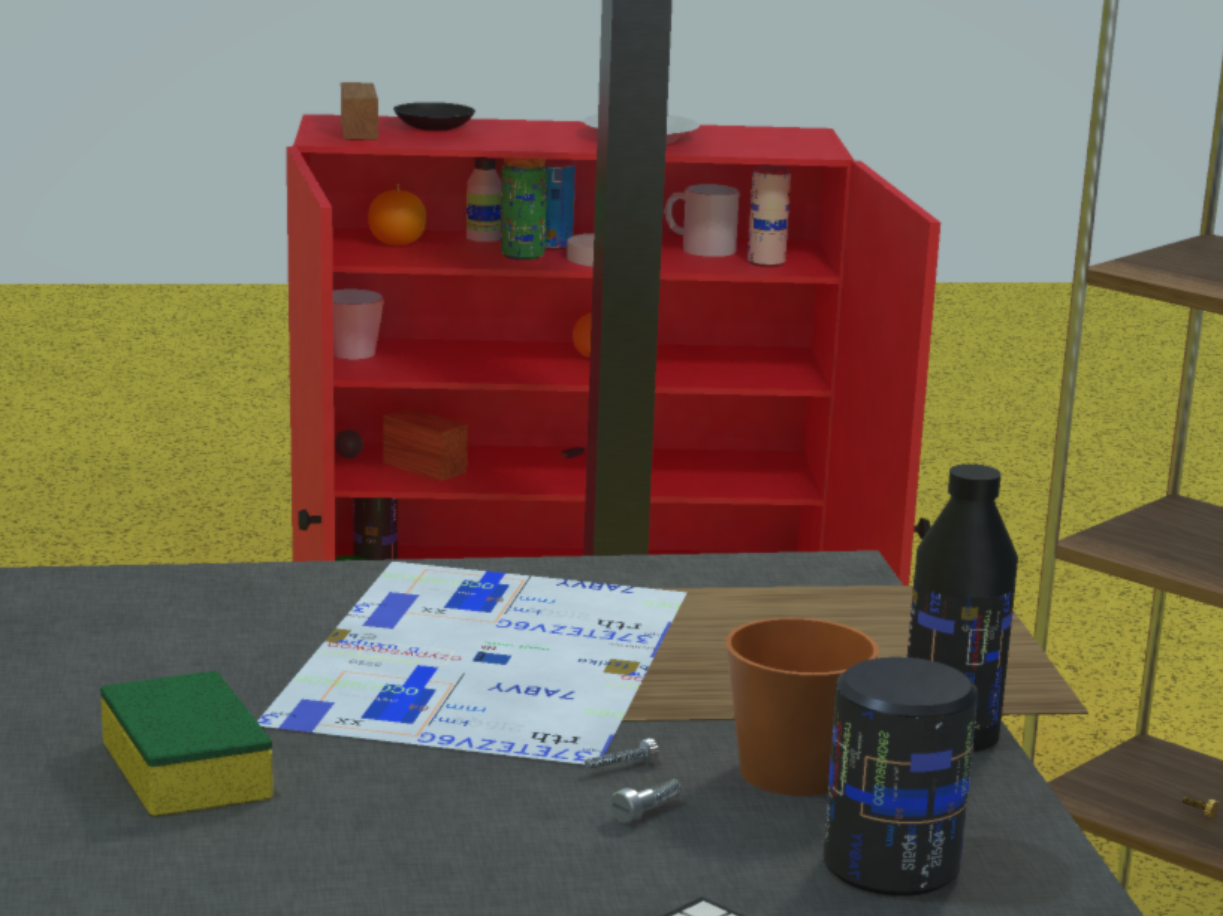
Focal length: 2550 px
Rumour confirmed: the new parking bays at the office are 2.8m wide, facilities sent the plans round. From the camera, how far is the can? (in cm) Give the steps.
Physical size ≈ 7.2 cm
Edge pixels: (831, 771), (968, 781)
Apparent size = √((968 - 831)² + (781 - 771)²) = 137 px
Depth = focal length · physical size / apparent size = 2550 · 7.2 / 137 = 134.0 cm
